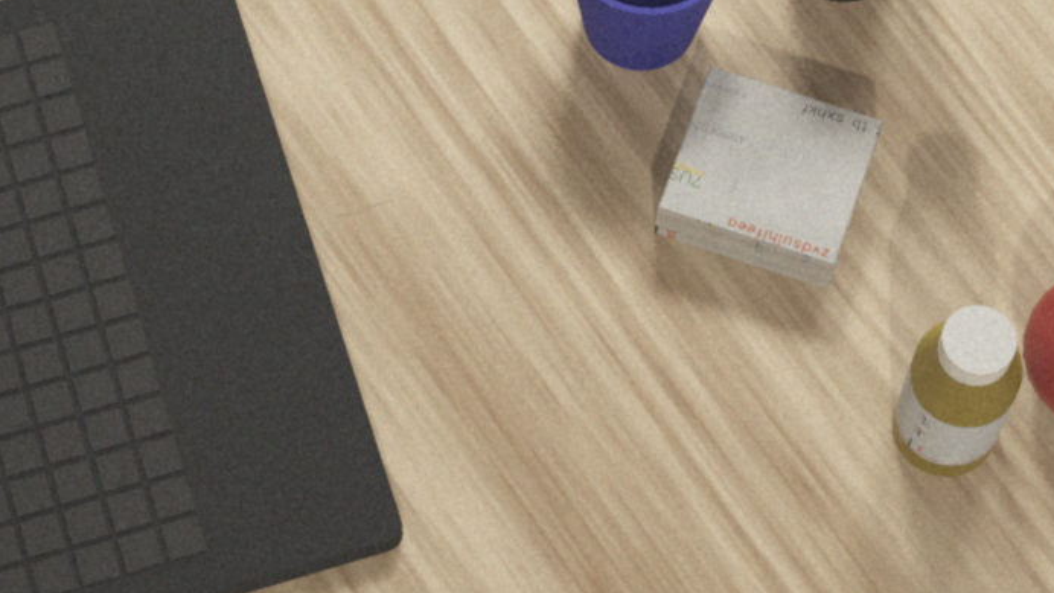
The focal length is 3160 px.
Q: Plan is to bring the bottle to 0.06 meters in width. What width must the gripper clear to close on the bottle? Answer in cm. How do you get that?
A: Depth ≈ 129.9 cm
Edges: (908, 370), (1009, 410)
Span in pixels = √((1009 − 908)² + (410 − 370)²) = 109 px
Physical span = depth × span in pixels ÷ focal length = 129.9 × 109 ÷ 3160 = 4.5 cm
